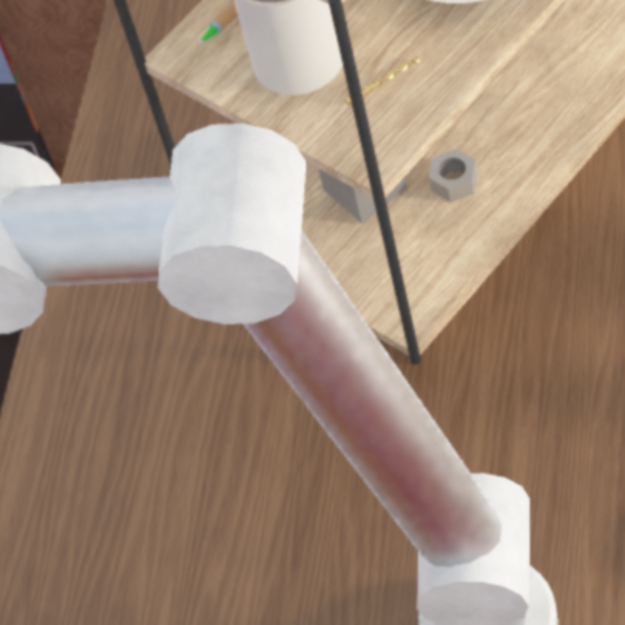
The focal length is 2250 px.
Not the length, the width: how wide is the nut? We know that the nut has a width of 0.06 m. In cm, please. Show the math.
Physical span ≈ 6.0 cm, as given
No estimate is needed, so the answer is 6.0 cm.
